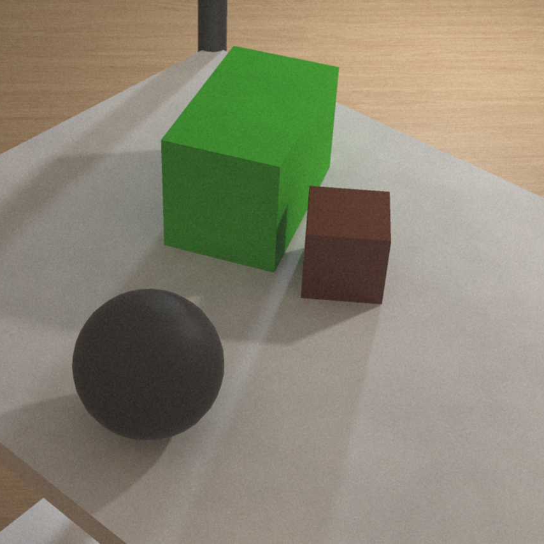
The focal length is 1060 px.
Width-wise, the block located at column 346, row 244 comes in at 1.4 in.
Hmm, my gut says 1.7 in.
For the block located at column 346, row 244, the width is 1.4 in.
